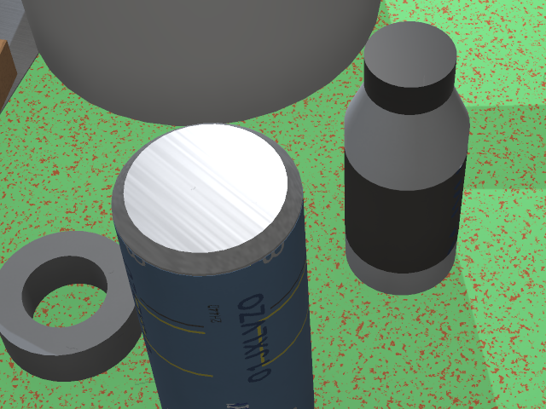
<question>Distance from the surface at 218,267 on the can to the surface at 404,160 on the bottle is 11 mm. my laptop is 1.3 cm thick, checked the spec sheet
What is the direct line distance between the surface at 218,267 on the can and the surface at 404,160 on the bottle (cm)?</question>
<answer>That 11 mm doesn't fit this picture. I'd estimate 10.8 cm.</answer>
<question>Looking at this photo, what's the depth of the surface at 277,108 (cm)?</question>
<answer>Roughly 52.9 cm</answer>
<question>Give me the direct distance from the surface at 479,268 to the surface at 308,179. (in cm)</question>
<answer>Roughly 8.1 cm</answer>
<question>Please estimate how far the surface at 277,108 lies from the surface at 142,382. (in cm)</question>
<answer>Roughly 14.1 cm</answer>
